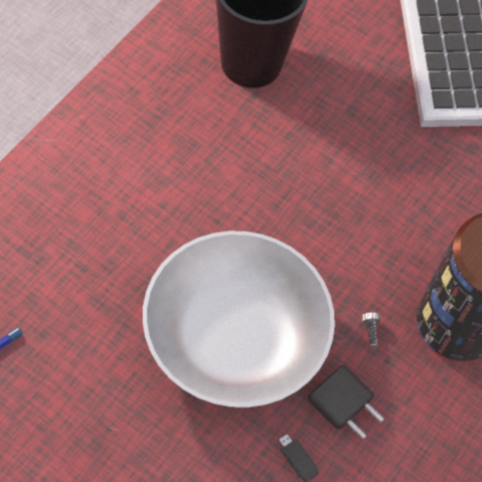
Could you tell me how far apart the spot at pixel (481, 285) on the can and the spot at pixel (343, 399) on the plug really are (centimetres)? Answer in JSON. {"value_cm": 13.9}
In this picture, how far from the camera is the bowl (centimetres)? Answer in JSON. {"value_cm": 87.9}
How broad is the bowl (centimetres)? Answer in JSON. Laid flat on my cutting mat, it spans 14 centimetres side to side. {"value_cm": 14}
